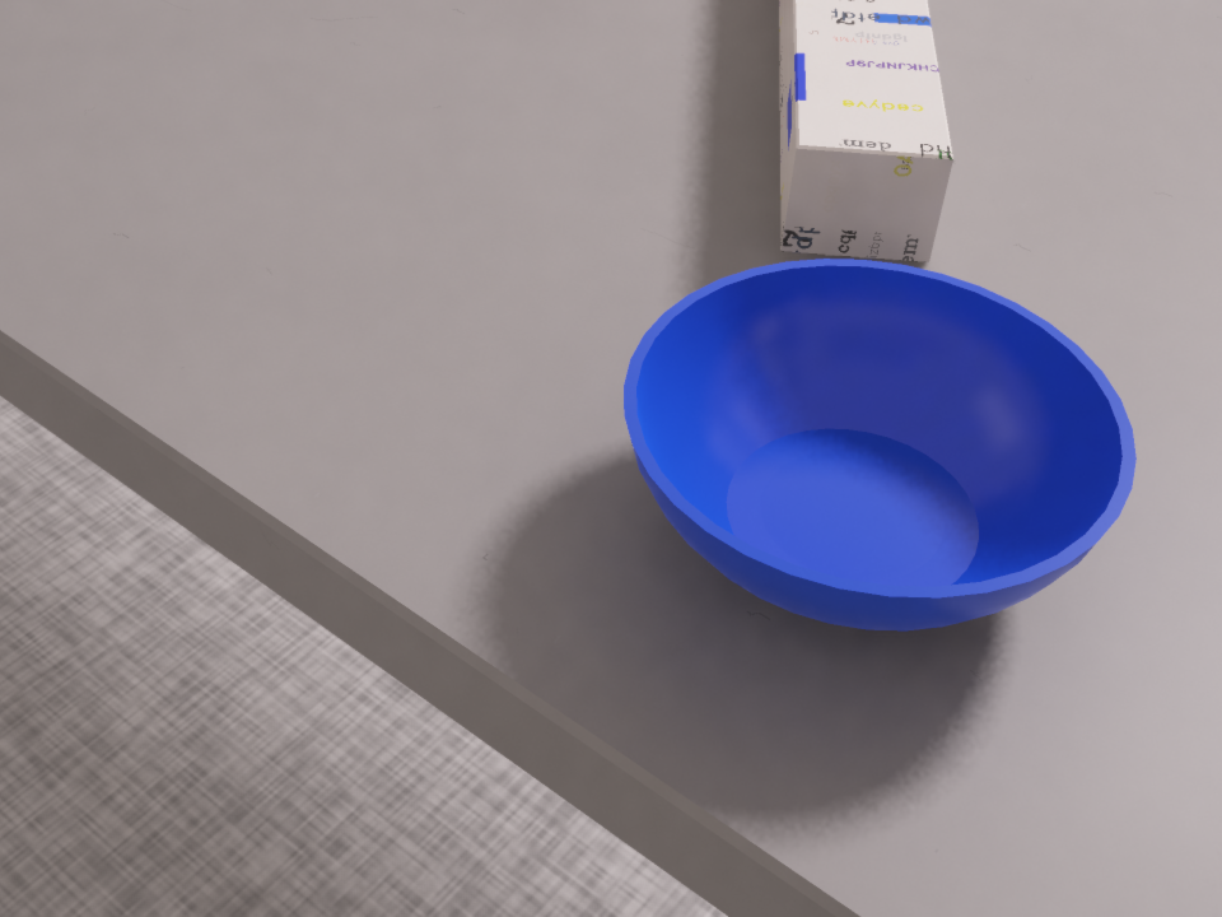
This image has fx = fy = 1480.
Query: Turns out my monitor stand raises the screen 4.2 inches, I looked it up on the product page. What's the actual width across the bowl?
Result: Maybe 4.4 inches.
